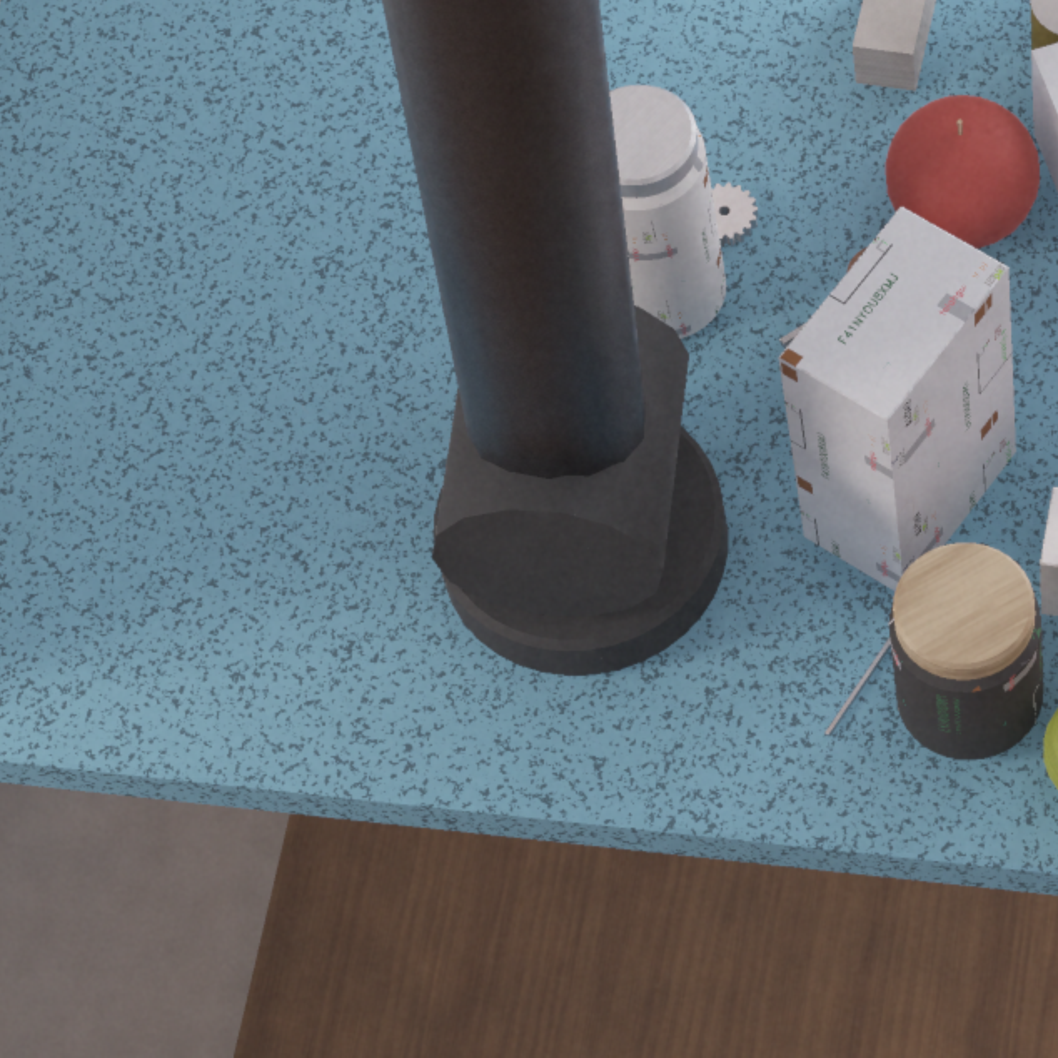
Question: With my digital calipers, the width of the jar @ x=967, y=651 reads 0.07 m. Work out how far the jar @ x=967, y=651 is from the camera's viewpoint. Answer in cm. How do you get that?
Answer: Real span = 7.0 cm (given)
Edge pixels: (891, 655), (1042, 647)
Span in the image = √((1042 − 891)² + (655 − 647)²) = 151 px
Focal length ≈ 3940 px
Distance from the camera = focal length × real span ÷ span in the image = 3940 × 7.0 ÷ 151 = 182.6 cm
